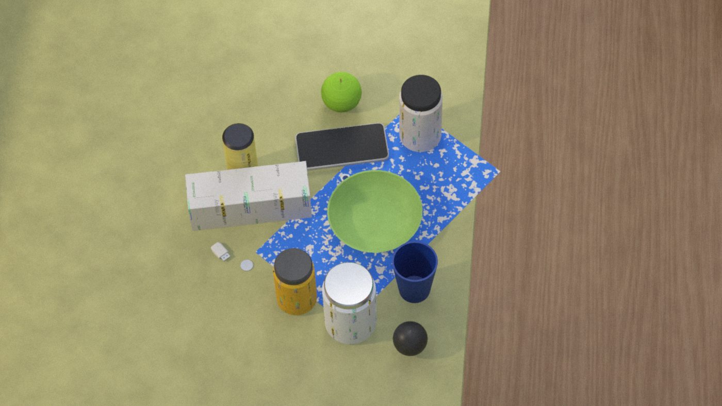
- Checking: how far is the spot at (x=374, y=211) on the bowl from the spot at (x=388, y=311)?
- around 0.19 meters
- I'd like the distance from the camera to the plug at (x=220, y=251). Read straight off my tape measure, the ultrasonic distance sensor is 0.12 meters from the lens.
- around 3.07 meters
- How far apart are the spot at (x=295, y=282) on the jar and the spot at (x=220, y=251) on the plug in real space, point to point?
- around 0.21 meters
